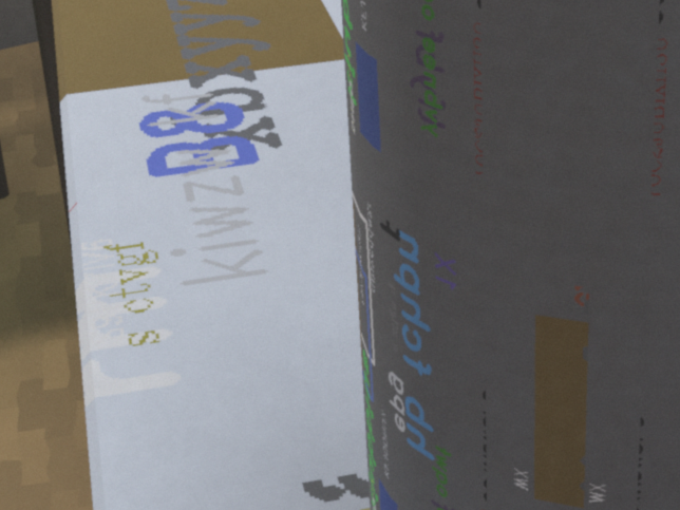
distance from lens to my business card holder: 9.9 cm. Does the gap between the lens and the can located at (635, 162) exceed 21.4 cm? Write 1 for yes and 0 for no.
0
